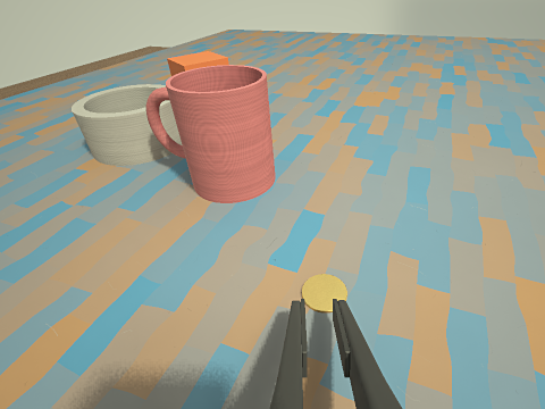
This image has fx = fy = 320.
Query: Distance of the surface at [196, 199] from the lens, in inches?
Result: 10.3
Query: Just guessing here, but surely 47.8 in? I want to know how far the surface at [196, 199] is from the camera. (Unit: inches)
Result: 10.3
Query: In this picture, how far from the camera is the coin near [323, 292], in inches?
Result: 6.9
